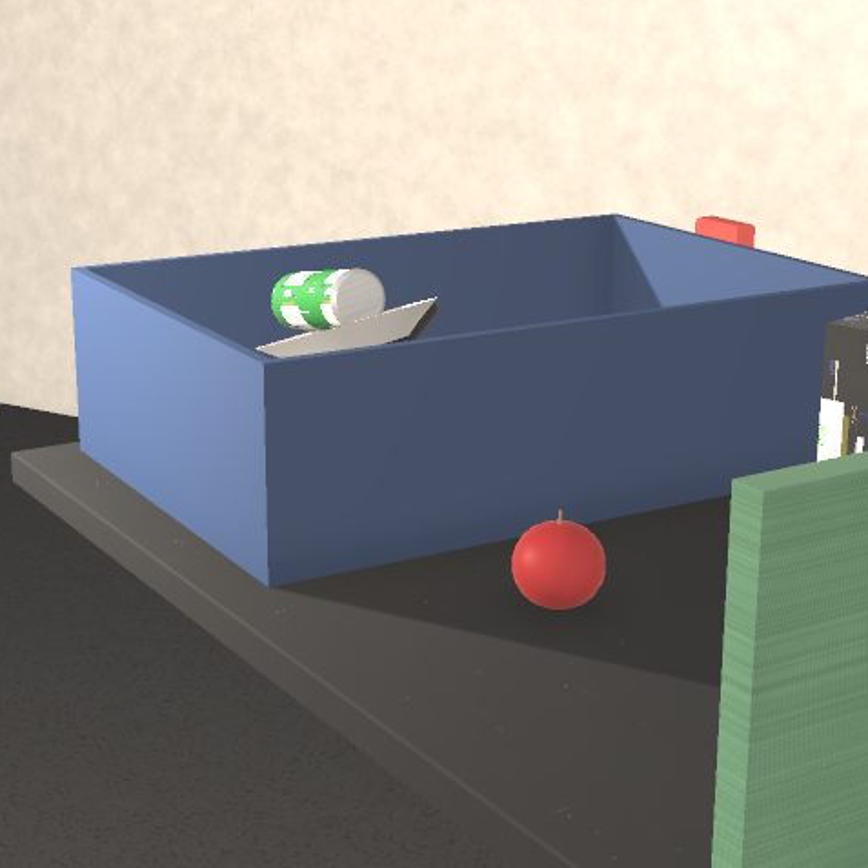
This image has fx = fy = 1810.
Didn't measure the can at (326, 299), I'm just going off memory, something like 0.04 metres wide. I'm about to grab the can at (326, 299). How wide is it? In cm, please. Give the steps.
Depth ≈ 157.1 cm
Opposite edges: (326, 272), (330, 328)
Apparent span = √((330 − 326)² + (328 − 272)²) = 56 px
Actual span = depth × apparent span / focal length = 157.1 × 56 / 1810 = 4.9 cm
